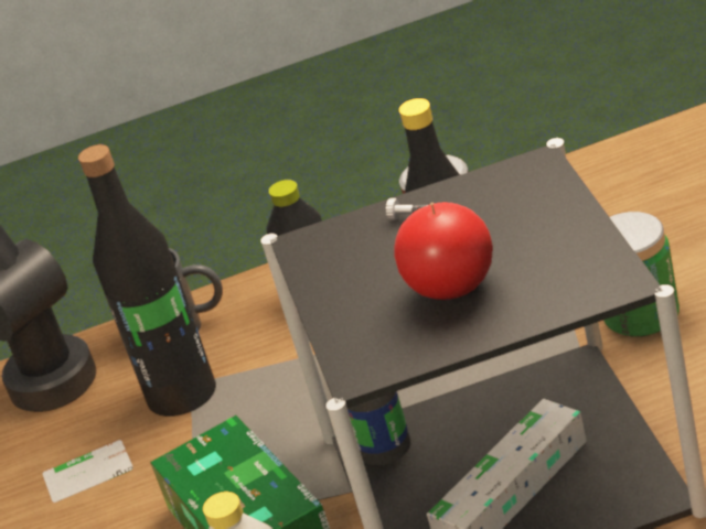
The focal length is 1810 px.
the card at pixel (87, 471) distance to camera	1.83 m.
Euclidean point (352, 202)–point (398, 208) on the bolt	2.17 m.
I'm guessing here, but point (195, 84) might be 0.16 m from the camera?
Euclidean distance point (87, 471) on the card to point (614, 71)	2.39 m.
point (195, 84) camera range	4.31 m.
